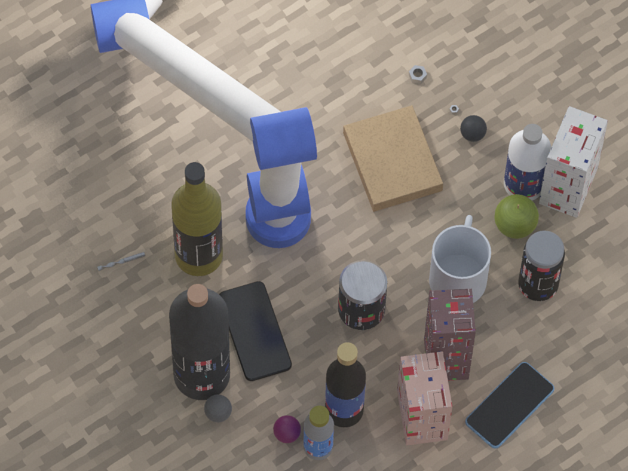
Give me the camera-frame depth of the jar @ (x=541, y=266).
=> 16 ft
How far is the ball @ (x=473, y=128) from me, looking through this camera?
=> 17 ft
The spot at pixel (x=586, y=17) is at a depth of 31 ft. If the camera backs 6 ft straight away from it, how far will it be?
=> 37 ft
